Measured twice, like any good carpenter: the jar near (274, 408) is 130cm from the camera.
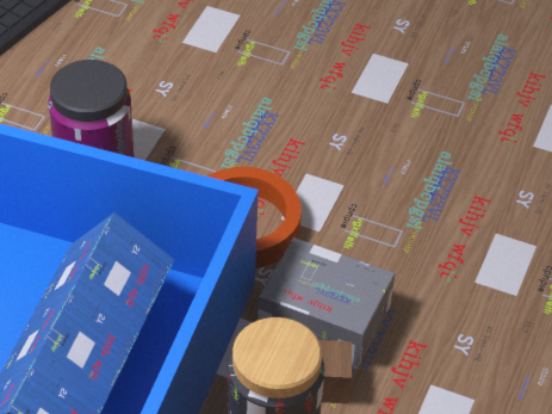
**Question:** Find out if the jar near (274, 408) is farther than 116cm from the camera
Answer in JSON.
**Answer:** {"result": true}

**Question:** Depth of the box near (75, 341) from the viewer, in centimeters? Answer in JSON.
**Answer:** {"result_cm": 141}

